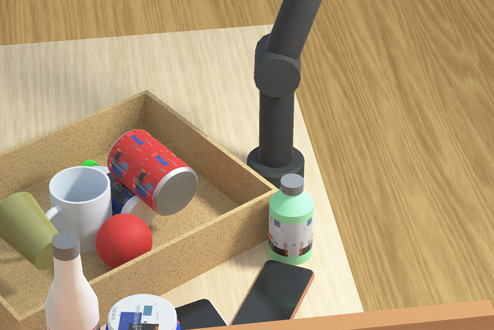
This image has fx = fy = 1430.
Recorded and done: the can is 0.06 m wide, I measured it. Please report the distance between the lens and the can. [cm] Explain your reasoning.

True size ~ 6.0 cm (as stated)
Edge pixels: (134, 192), (170, 151)
Size in pixels = sqrt((170 - 134)**2 + (192 - 151)**2) = 55 px
Distance from the camera = focal length * true size / size in pixels = 1430 * 6.0 / 55 = 156.0 cm
